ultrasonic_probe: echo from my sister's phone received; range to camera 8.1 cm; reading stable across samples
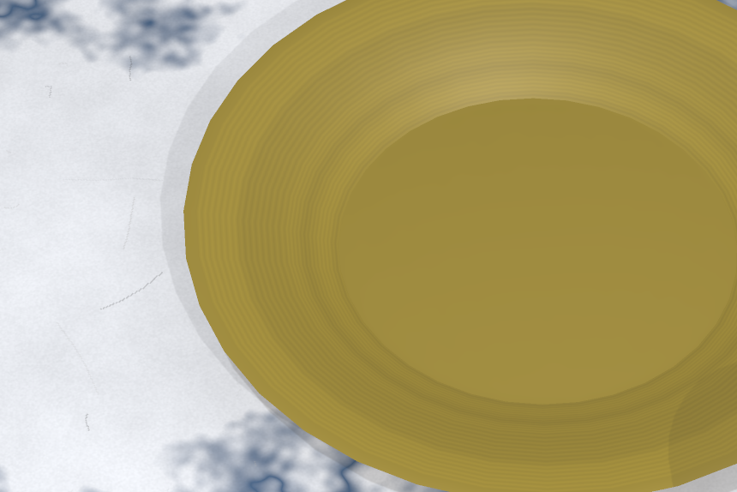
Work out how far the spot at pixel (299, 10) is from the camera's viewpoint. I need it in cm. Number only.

87

